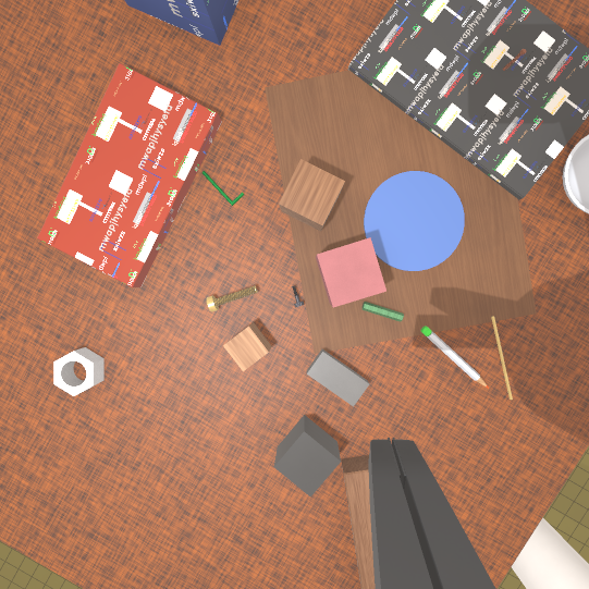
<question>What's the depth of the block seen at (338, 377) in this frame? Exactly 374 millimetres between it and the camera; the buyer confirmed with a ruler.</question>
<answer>374 millimetres.</answer>
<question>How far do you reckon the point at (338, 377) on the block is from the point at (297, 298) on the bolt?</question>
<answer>85 millimetres.</answer>
